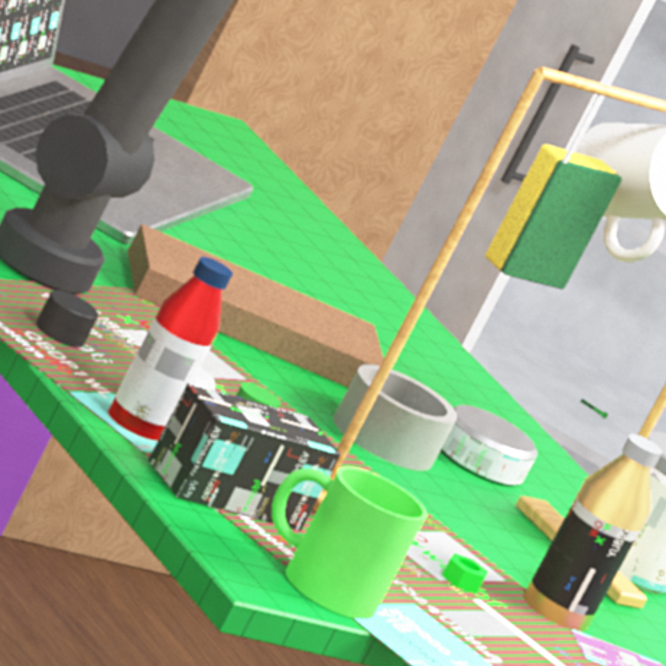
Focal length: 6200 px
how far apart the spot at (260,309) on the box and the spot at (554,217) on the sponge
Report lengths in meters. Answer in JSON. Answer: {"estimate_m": 0.42}
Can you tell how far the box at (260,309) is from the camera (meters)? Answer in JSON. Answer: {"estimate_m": 5.35}
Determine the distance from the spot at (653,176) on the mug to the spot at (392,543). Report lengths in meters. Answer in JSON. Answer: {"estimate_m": 0.42}
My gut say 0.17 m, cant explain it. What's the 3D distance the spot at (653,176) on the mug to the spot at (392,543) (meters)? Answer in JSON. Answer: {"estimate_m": 0.42}
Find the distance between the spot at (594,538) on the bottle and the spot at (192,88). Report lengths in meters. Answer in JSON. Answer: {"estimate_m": 1.55}
